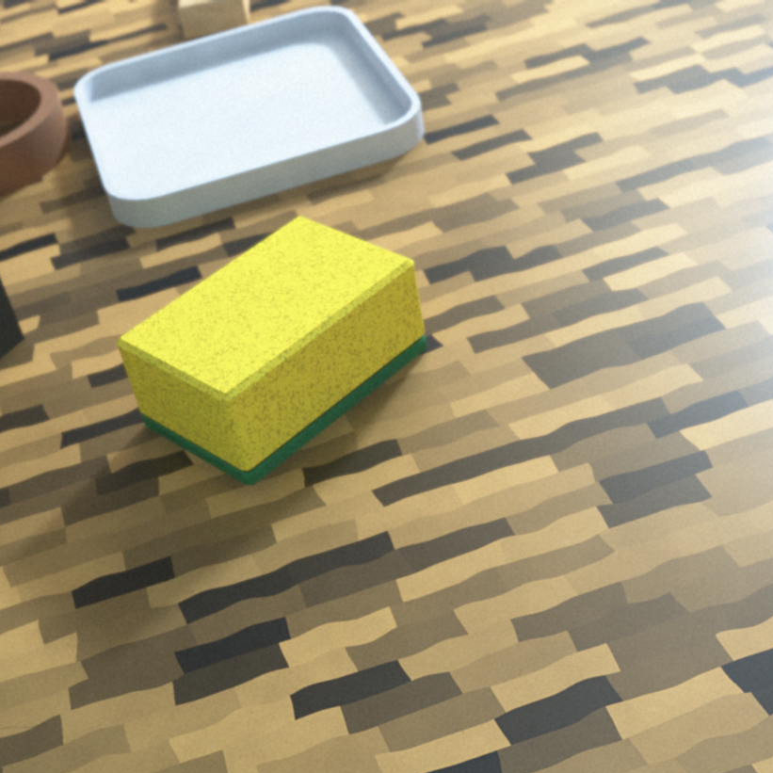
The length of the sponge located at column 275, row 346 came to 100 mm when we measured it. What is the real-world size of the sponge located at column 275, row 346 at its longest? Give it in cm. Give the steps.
Actual span = 10.0 cm (your figure)
There's nothing to calculate: the length is 10.0 cm.
